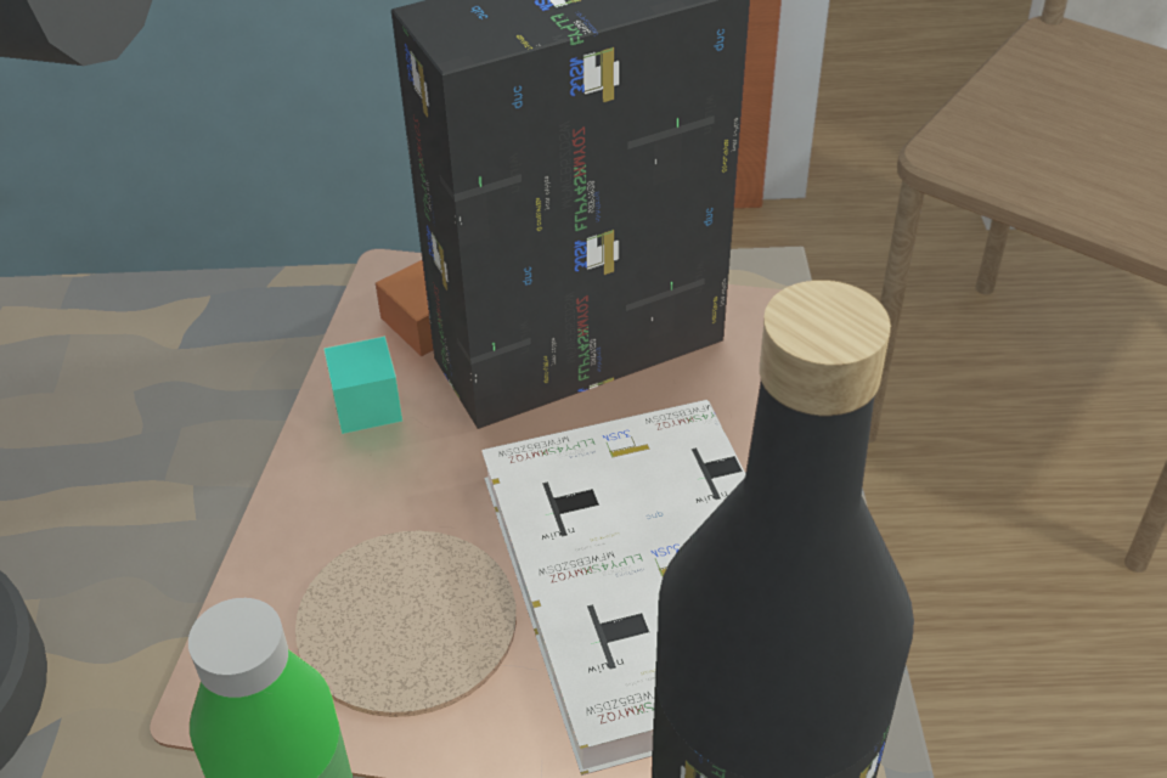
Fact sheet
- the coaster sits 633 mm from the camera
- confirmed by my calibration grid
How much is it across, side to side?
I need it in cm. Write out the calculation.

Distance: about 63.3 cm (given)
Edges: (296, 624), (516, 624)
Size in pixels = 516 - 296 = 220 px
Focal length: about 1390 px
Physical size = distance * size in pixels / focal length = 63.3 * 220 / 1390 = 10.0 cm
